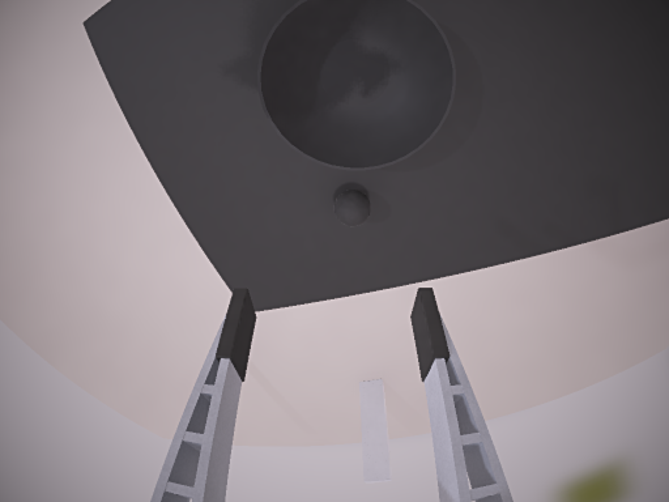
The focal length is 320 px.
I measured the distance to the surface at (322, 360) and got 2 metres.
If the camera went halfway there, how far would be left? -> 1 metre.
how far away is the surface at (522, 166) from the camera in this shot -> 0.305 metres.
